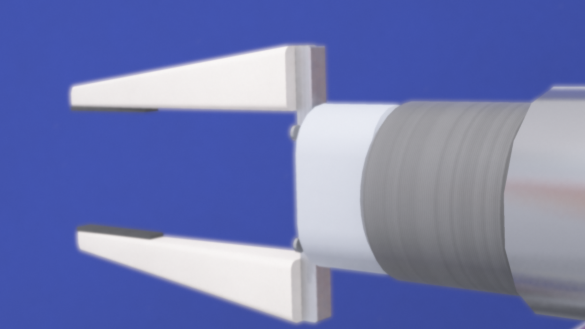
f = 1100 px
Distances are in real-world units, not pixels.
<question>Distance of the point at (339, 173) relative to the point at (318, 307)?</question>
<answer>Approx. 5 cm</answer>
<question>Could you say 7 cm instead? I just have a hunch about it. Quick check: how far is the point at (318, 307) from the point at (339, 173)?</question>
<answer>Approx. 5 cm</answer>
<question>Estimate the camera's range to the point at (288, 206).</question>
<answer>Approx. 139 cm</answer>
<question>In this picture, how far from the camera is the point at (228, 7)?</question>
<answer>Approx. 146 cm</answer>
